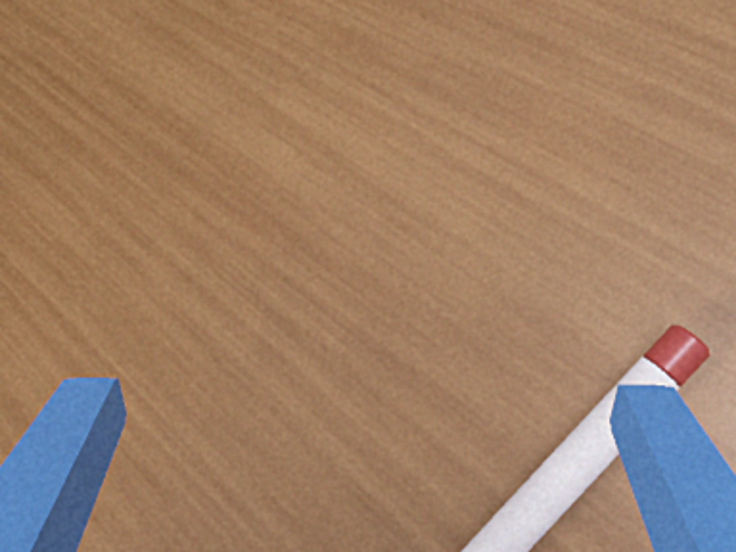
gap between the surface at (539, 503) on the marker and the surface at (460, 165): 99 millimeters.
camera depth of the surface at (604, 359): 189 millimeters.
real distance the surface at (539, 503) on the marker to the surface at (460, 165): 99 millimeters.
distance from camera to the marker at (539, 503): 175 millimeters.
